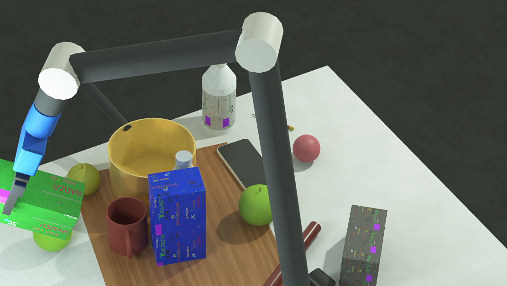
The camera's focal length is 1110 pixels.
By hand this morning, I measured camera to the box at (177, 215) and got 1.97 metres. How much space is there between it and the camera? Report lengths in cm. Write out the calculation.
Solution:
Depth = 197.0 cm (your figure)
So the depth is 197.0 cm.
